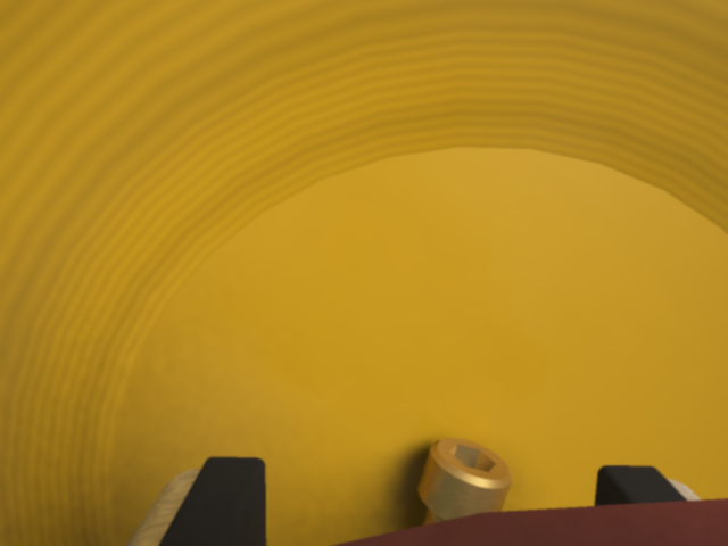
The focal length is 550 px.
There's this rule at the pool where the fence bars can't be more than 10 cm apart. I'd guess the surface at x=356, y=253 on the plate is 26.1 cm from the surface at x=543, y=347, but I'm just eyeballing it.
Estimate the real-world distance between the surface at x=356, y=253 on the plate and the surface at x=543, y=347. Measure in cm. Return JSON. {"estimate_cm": 4}
